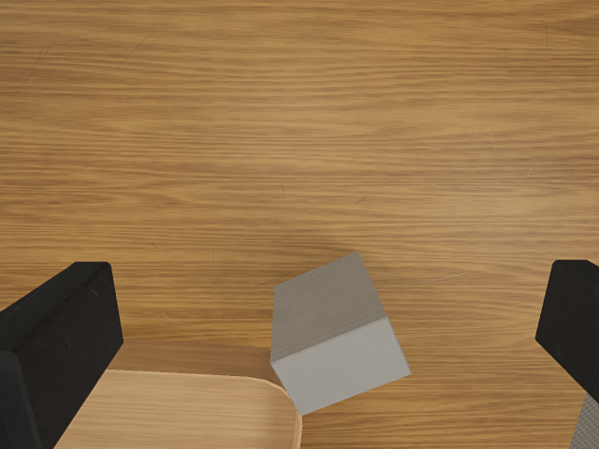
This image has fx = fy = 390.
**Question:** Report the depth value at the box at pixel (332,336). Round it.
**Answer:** The box at pixel (332,336) sits about 0.18 m away.

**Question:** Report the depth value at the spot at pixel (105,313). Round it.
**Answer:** Somewhere near 0.08 m.

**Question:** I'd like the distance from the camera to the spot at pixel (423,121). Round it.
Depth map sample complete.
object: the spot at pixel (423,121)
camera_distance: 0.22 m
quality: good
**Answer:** 0.22 m.

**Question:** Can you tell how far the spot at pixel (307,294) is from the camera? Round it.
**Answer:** 0.22 m.

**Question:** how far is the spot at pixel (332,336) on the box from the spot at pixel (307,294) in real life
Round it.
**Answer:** 0.05 m

